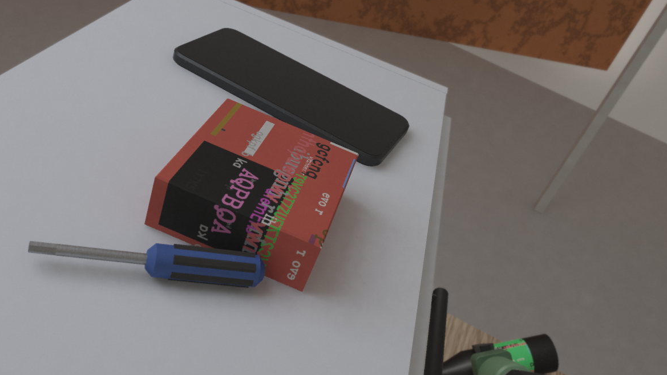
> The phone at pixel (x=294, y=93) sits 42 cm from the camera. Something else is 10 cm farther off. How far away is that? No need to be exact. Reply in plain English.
That comes to 52 cm.
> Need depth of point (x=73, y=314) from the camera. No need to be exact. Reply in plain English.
Depth: 24 cm.
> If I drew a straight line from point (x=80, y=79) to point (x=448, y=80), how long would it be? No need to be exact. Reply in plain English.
Straight line: 395 cm.
